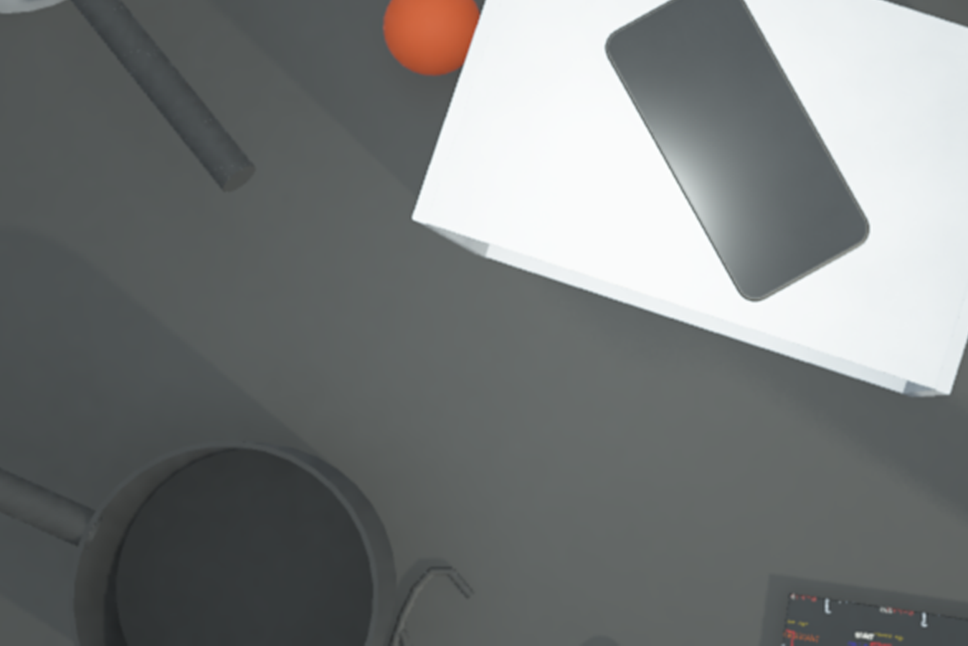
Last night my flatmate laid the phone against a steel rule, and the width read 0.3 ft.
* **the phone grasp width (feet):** 0.3
